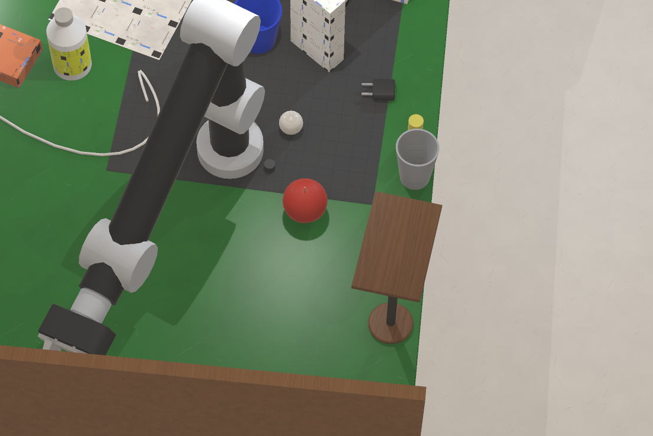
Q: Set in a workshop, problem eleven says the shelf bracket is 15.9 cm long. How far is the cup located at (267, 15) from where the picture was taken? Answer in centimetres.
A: 347 centimeters.
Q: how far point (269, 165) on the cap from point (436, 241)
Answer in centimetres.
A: 85 centimeters.
